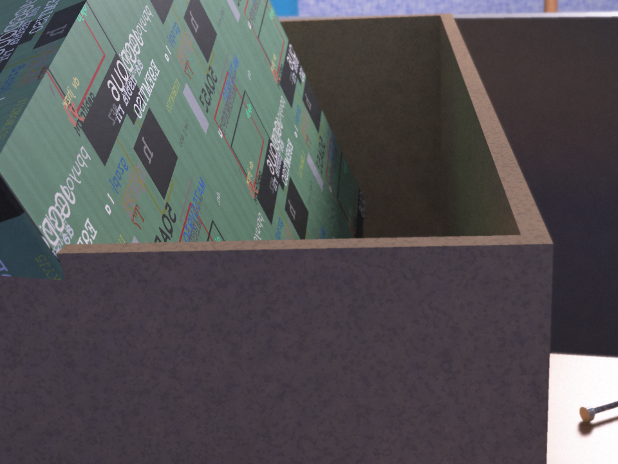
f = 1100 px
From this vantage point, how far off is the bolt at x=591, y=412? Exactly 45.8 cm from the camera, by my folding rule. 45.8 cm
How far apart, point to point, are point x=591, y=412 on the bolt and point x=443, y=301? 28.5 cm
